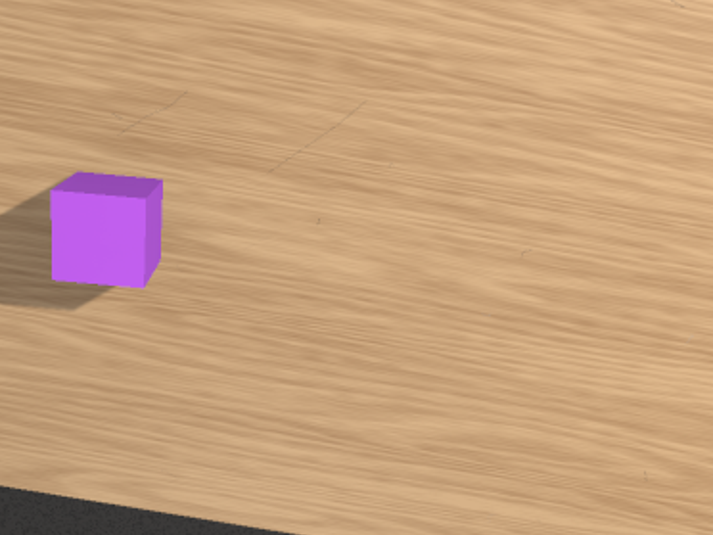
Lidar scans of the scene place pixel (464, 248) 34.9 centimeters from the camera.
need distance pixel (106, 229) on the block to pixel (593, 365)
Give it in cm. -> about 22.4 centimeters
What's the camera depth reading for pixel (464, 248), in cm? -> 34.9 centimeters
